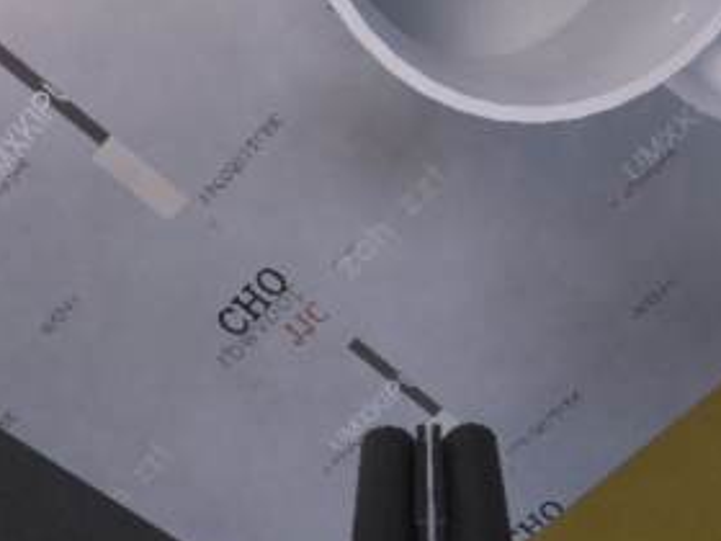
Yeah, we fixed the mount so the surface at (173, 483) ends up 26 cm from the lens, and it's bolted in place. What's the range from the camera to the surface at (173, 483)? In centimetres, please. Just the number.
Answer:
26
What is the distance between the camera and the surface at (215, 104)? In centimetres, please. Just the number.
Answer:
21.5
